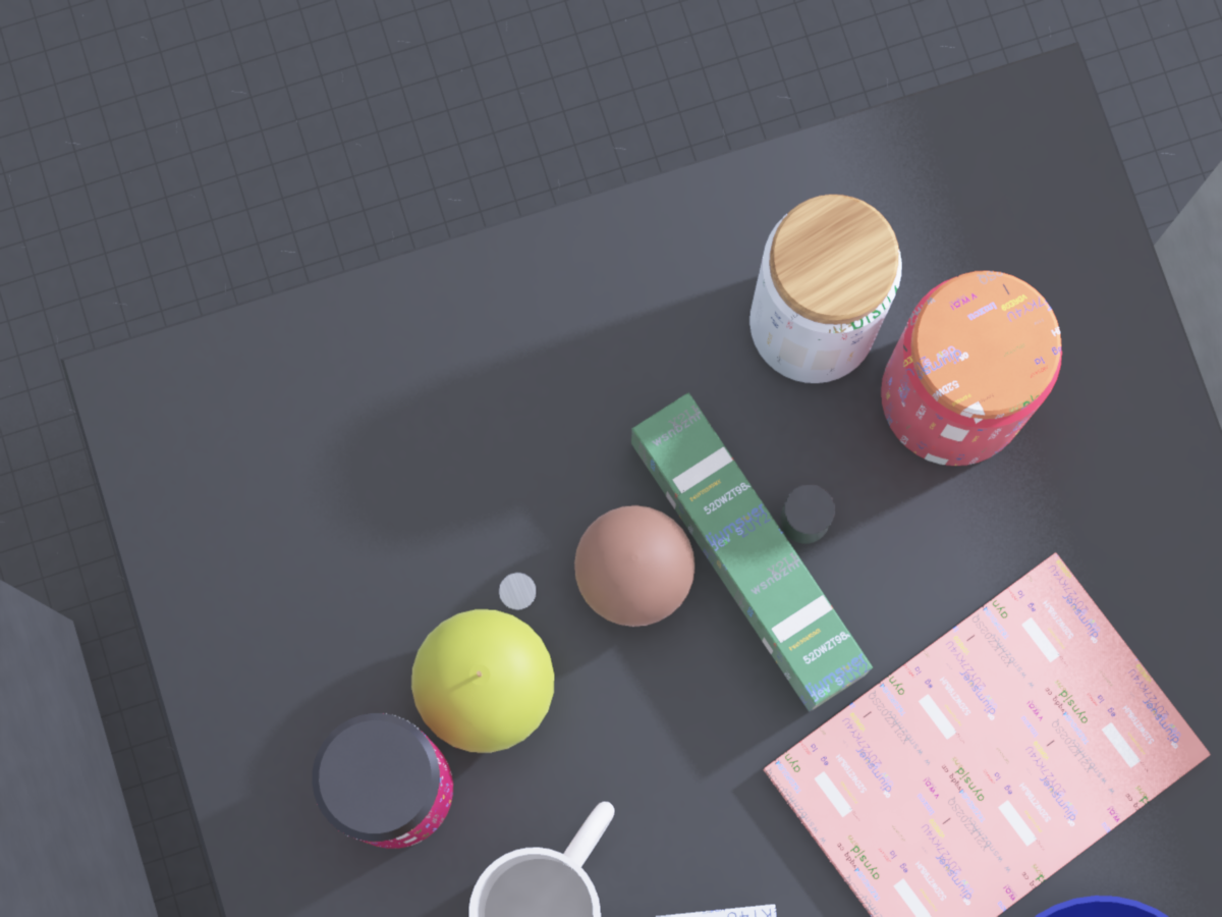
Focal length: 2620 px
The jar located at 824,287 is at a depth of 1.4 metres.
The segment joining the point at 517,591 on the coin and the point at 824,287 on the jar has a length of 0.3 metres.
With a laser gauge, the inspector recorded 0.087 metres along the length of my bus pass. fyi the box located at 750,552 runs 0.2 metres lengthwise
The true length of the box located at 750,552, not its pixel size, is 0.2 metres.
